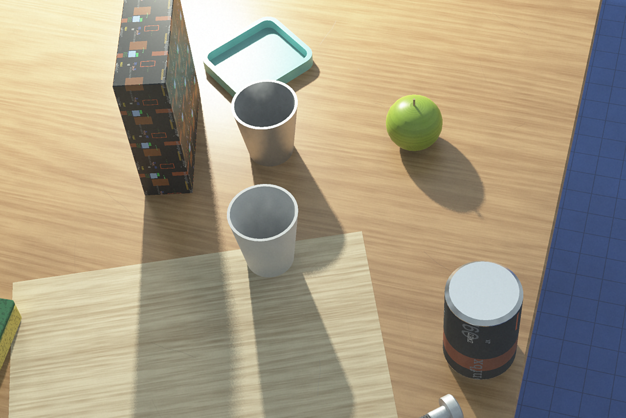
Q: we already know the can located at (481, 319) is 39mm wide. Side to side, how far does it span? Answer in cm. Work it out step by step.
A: True size ≈ 3.9 cm, as given
No estimate is needed, so the answer is 3.9 cm.
